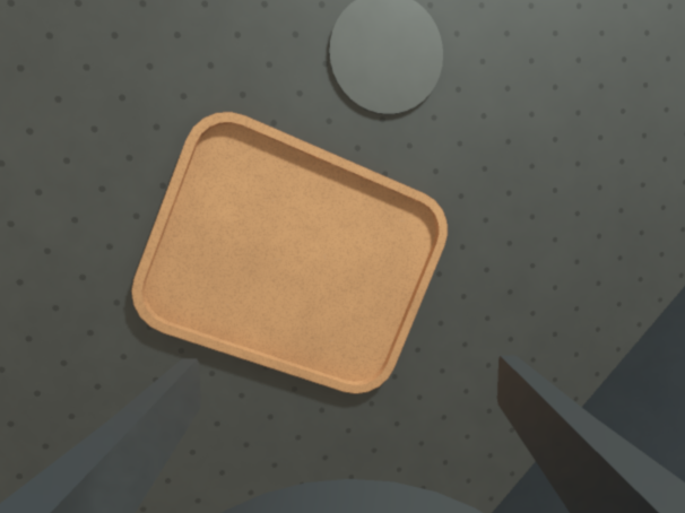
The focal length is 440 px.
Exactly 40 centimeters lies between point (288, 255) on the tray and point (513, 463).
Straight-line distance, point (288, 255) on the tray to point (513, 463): 40 centimeters.
